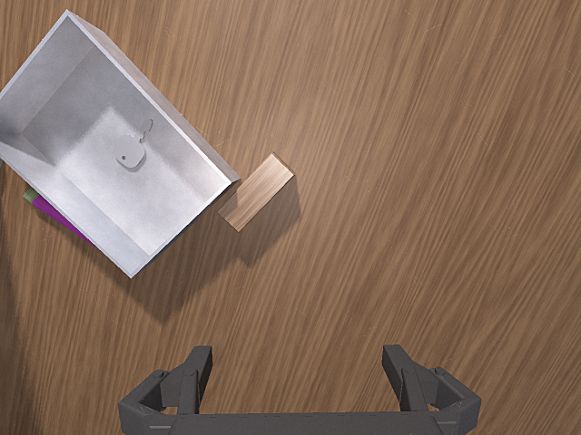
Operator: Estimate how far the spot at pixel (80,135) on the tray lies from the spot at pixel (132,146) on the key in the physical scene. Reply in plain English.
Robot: Close to 5.3 centimetres.
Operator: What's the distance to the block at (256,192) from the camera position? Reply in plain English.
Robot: It's 27.1 centimetres away.
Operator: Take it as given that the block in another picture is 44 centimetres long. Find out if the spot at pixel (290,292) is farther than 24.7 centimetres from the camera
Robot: Yes
